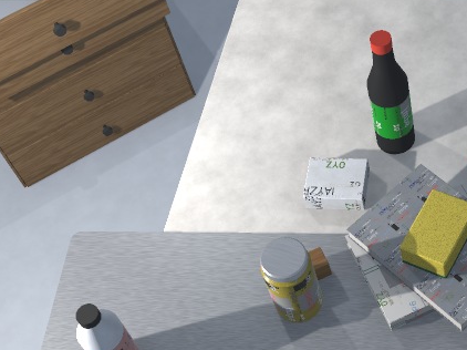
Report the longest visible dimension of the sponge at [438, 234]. 0.11 m.
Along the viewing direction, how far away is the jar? 1.37 m.
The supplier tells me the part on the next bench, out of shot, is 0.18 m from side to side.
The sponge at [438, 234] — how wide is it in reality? 0.07 m.
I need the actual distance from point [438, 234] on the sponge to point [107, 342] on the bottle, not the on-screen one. 0.46 m.
